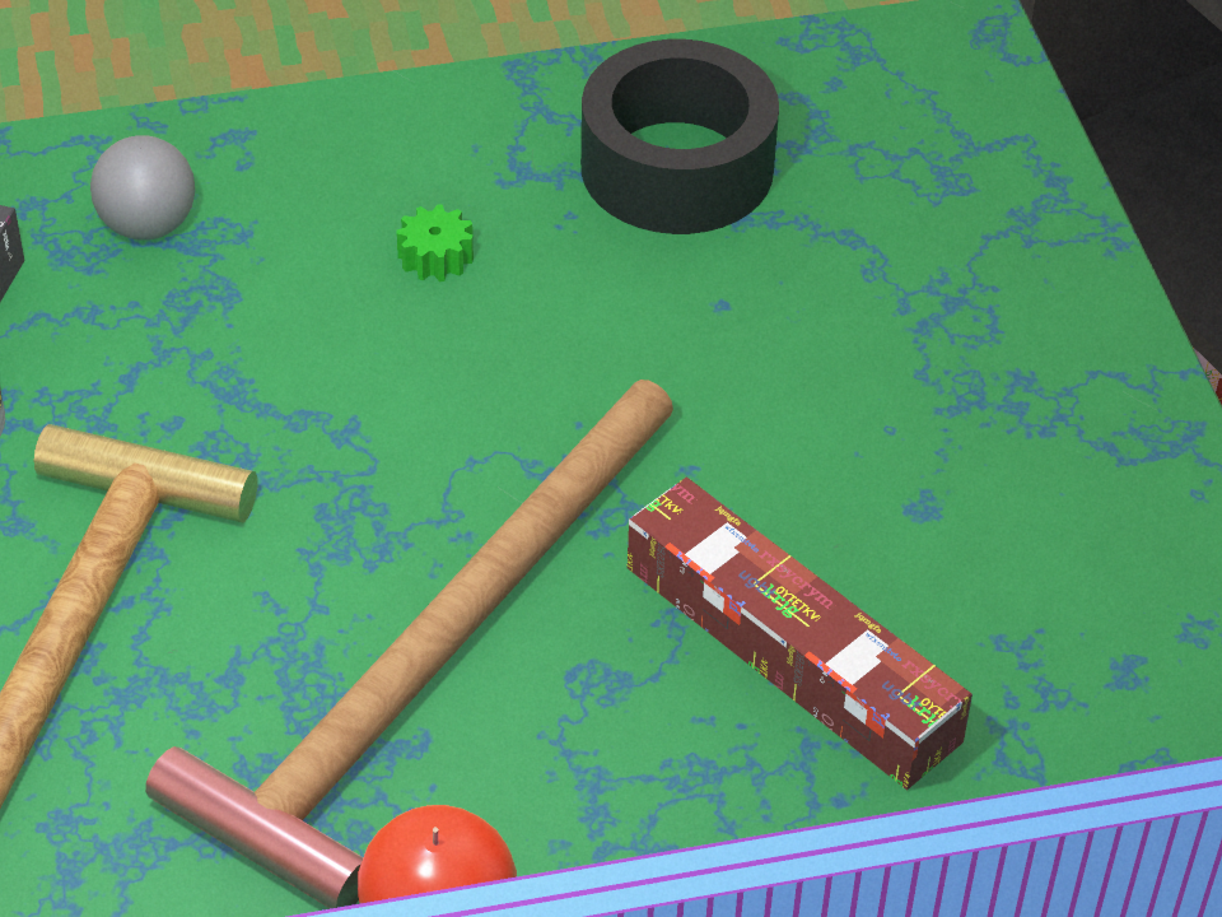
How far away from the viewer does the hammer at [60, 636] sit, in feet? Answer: 4.5 feet
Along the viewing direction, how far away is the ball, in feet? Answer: 5.1 feet
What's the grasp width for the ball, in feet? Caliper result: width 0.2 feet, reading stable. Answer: 0.2 feet
